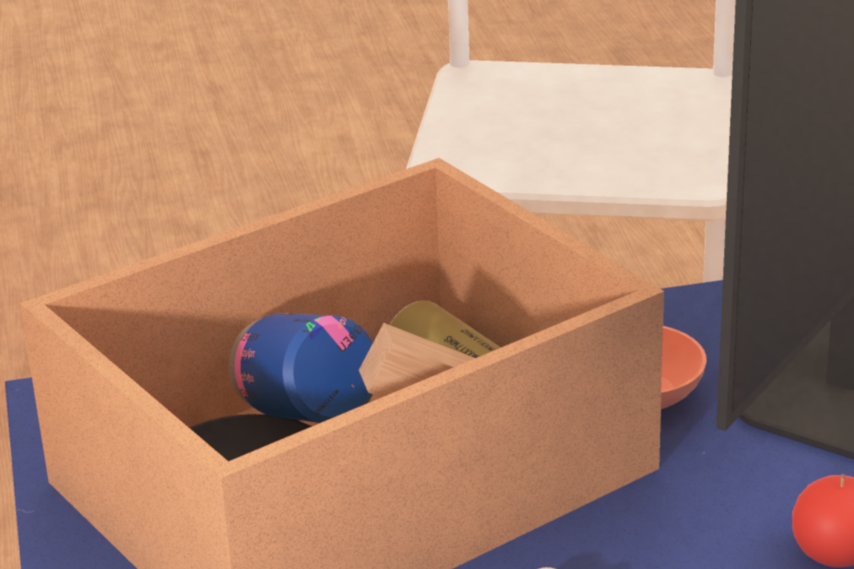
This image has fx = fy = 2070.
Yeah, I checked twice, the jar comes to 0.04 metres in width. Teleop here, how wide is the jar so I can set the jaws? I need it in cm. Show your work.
Physical size: about 4.0 cm (from the question)
No estimate is needed, so the answer is 4.0 cm.
